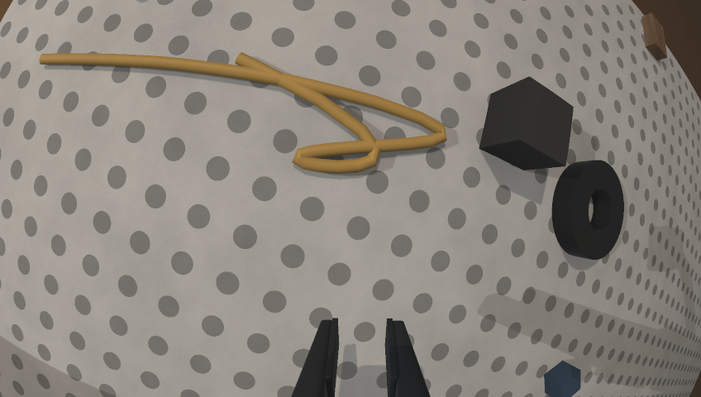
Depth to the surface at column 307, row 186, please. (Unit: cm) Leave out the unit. 16.6
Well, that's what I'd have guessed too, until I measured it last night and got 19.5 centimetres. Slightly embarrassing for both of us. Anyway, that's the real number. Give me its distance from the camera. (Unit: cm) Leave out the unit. 19.5
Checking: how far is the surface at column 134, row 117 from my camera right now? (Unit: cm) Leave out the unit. 17.2
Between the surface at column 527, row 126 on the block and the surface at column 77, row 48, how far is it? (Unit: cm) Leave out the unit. 30.7
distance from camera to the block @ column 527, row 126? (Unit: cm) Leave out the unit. 17.7
